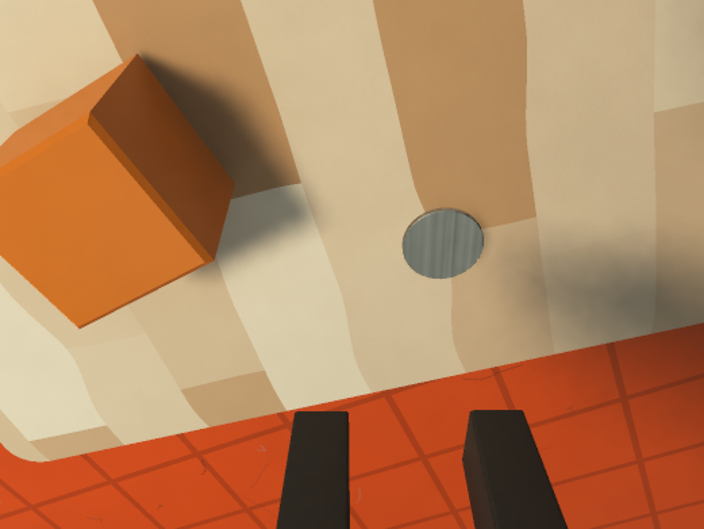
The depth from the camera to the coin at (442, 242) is 18.5 centimetres.
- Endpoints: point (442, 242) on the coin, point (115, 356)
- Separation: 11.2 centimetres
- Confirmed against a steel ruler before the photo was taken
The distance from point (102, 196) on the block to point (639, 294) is 15.8 centimetres.
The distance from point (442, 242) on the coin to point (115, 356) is 11.2 centimetres.
